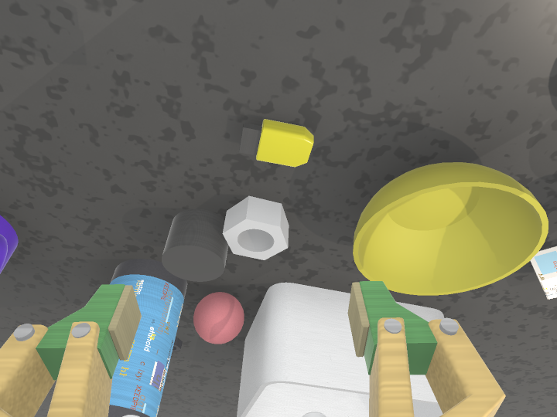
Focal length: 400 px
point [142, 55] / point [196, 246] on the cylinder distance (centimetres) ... 11.5
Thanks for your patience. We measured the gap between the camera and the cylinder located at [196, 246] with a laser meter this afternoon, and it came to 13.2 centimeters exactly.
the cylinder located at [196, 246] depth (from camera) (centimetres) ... 13.2
